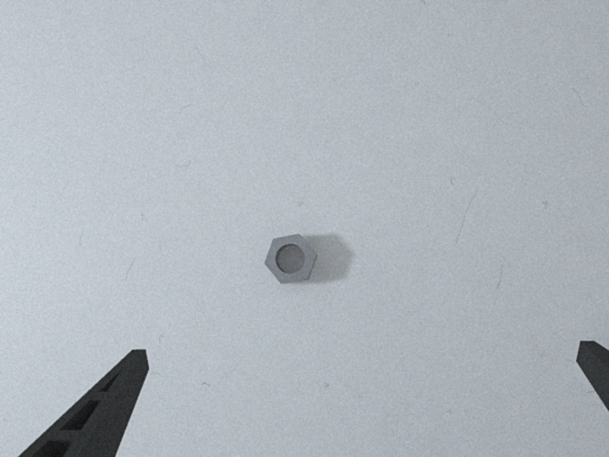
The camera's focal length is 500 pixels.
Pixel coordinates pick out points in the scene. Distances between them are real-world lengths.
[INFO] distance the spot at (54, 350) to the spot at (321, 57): 17.8 centimetres.
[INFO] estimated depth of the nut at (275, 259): 20.8 centimetres.
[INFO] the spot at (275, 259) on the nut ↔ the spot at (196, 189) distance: 5 centimetres.
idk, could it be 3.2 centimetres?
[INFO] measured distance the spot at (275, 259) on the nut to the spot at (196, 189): 5 centimetres.
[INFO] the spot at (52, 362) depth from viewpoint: 22.3 centimetres.
